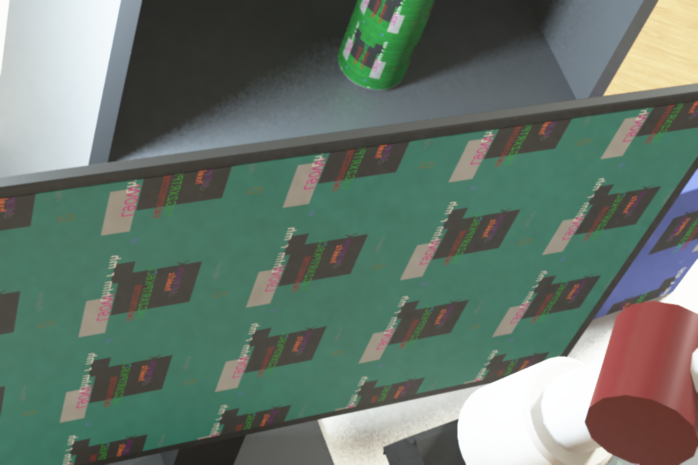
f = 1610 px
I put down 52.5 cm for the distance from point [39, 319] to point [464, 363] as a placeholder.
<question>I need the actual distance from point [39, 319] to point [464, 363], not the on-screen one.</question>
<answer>39.8 cm</answer>
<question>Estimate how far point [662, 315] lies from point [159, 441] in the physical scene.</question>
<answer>47.1 cm</answer>
